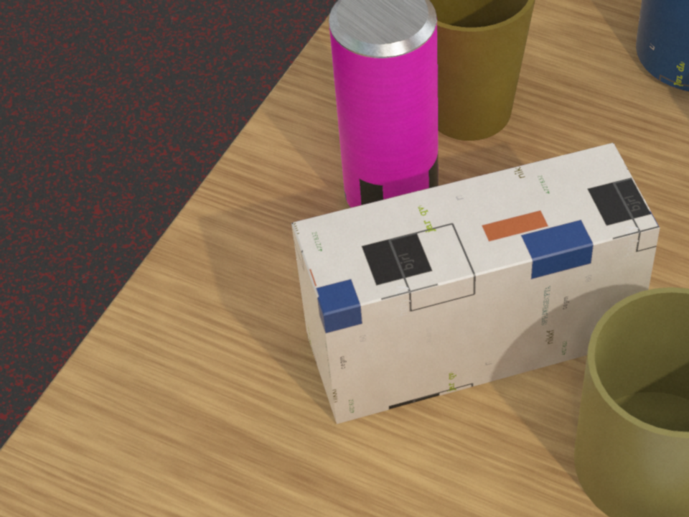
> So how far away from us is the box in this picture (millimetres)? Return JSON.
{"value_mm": 648}
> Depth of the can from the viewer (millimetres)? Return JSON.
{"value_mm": 701}
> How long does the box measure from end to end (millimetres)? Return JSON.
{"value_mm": 177}
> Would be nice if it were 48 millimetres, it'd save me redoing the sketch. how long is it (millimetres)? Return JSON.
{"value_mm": 177}
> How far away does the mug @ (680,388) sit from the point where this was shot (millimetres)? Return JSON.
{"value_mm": 706}
